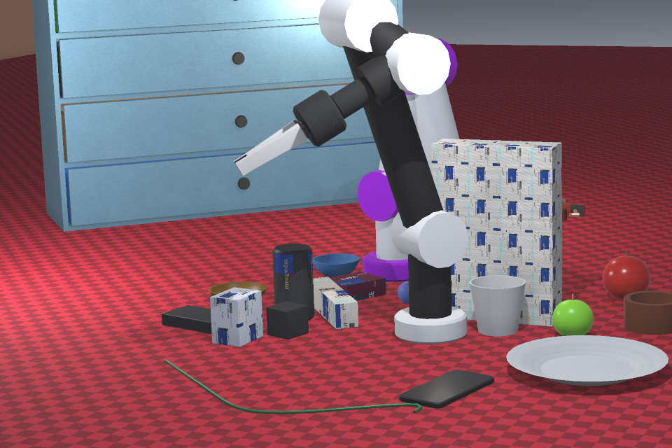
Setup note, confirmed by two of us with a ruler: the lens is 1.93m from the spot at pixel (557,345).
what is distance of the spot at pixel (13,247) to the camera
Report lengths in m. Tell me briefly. 2.63m from the camera.
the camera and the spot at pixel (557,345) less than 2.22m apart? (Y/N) Y
